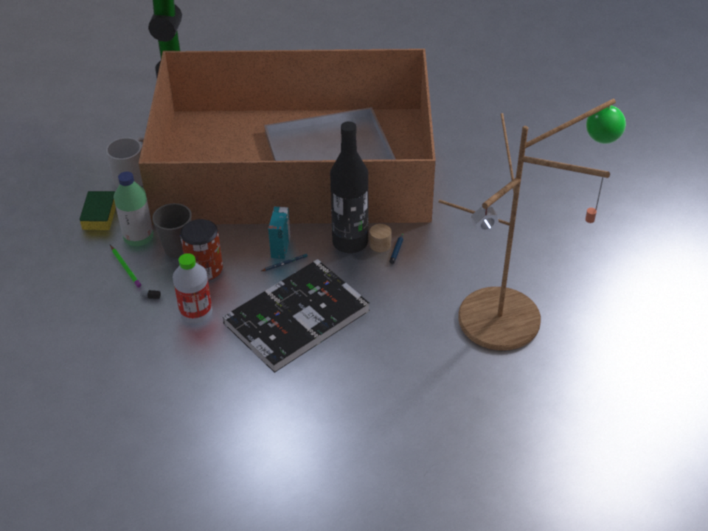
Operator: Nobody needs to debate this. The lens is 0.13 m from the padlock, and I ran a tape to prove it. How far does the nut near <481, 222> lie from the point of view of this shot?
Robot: approximately 1.7 m
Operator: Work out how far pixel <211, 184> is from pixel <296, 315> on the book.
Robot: approximately 0.35 m
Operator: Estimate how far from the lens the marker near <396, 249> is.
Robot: approximately 2.15 m
